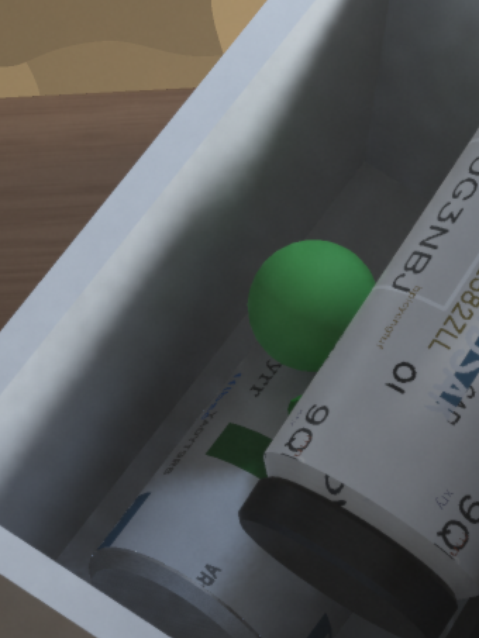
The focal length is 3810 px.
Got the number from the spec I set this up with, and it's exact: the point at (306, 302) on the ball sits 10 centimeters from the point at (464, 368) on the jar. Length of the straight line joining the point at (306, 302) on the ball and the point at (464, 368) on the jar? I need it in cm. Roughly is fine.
10 centimeters
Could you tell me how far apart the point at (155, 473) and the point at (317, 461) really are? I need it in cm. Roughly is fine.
14 centimeters
